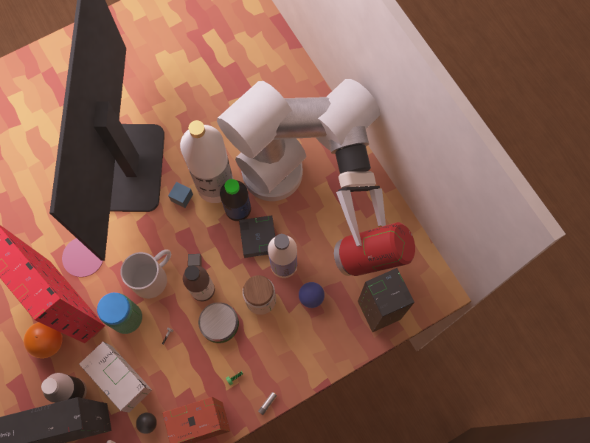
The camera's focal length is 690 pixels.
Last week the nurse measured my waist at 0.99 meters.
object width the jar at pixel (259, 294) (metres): 0.07
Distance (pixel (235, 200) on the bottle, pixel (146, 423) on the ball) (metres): 0.49
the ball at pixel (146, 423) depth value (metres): 1.42
